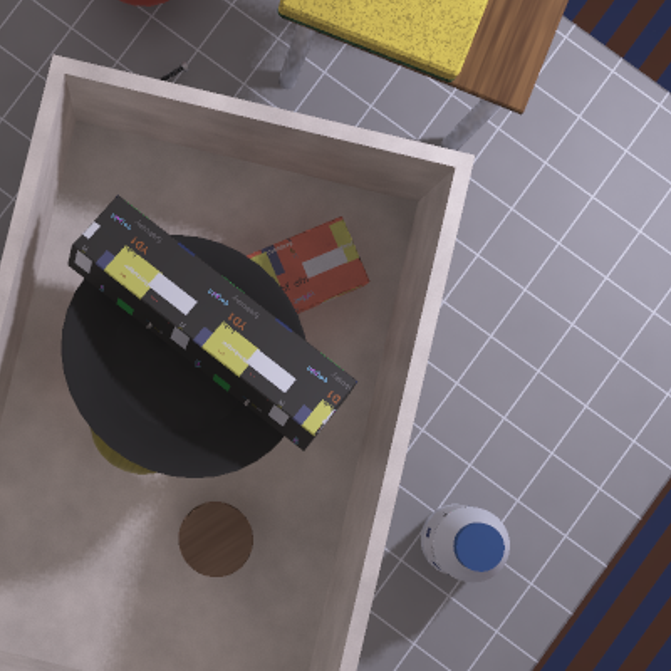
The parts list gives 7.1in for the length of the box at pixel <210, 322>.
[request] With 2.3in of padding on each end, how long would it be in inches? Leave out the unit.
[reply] 11.7
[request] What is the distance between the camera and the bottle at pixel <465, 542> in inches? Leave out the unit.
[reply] 46
